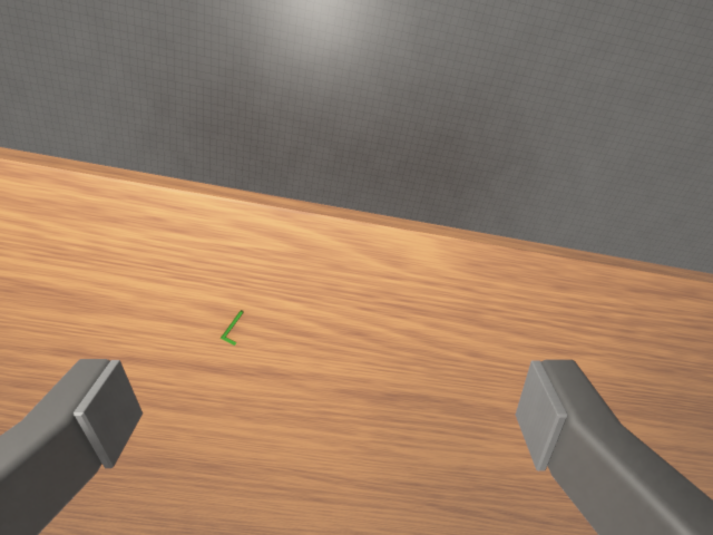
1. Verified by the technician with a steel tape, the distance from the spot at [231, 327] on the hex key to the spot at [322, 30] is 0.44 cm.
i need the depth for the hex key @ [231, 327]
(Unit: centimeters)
Approx. 45.3 cm.
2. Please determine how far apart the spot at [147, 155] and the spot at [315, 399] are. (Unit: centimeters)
Approx. 98.7 cm.
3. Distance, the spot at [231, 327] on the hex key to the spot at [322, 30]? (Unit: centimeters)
Roughly 86.9 cm. The 0.44 cm figure must have the wrong number or unit.
